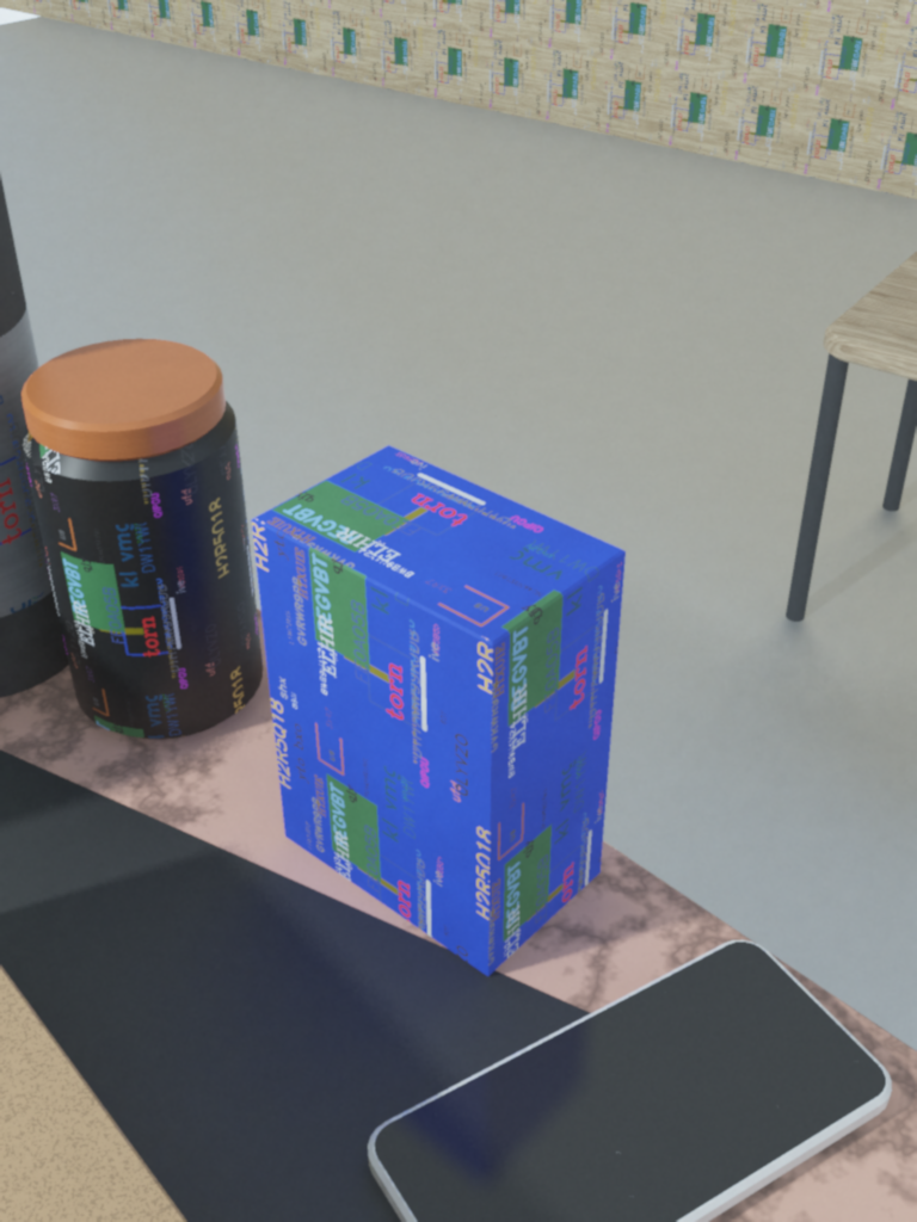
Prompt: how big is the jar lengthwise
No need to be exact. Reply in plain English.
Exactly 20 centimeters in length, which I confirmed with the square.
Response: The overall length of the jar works out to 20 centimeters.

